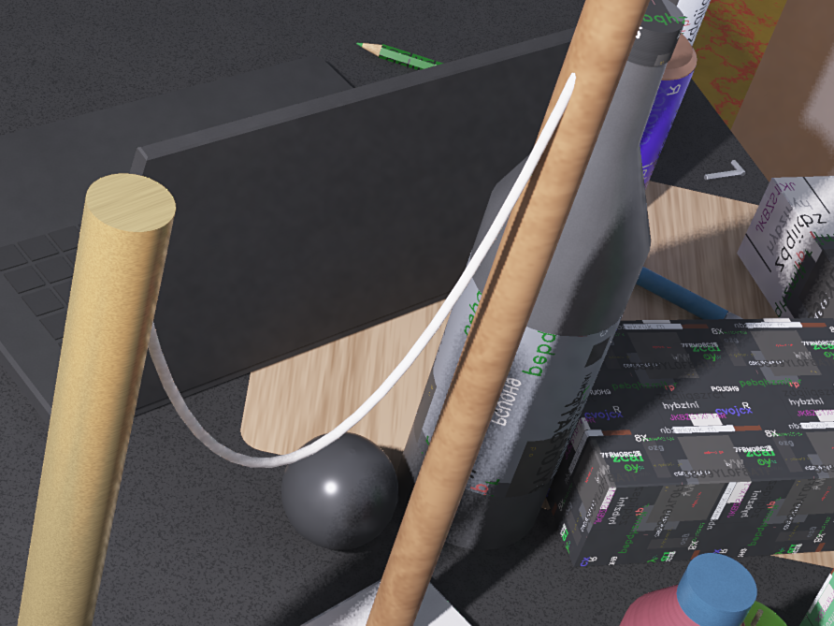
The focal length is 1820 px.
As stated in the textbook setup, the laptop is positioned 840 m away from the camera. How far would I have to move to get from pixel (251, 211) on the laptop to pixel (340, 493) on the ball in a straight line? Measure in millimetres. roughly 139 mm
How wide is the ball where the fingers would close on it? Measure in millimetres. roughly 55 mm
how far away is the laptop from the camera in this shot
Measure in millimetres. Roughly 844 mm. The 840 m figure must have the wrong number or unit.
